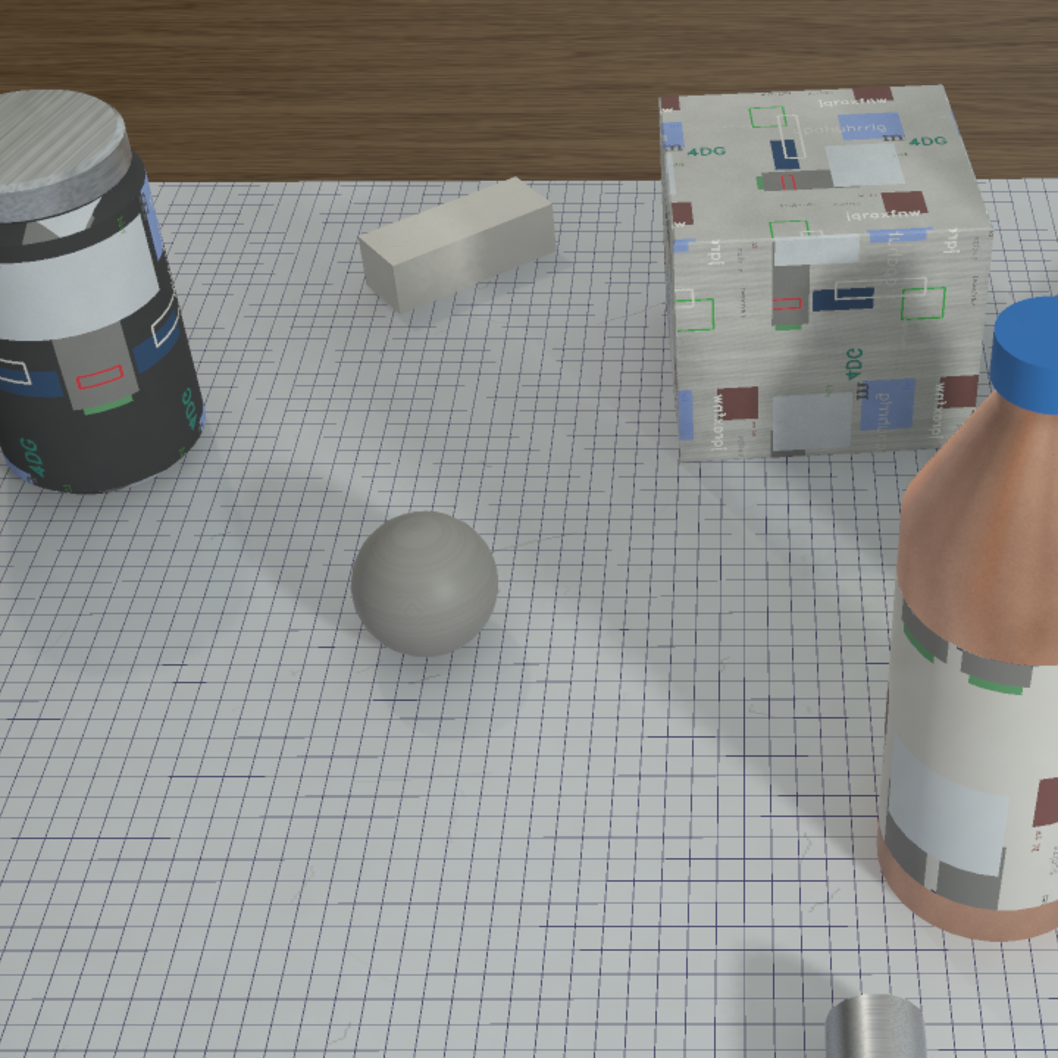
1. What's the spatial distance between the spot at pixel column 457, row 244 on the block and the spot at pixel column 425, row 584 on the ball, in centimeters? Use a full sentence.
The vector from the spot at pixel column 457, row 244 on the block to the spot at pixel column 425, row 584 on the ball has a length of 23.2 centimeters.
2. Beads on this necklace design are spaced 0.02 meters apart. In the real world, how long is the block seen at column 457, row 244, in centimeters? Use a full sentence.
Along its longest axis, the block seen at column 457, row 244 measures 8.6 centimeters.
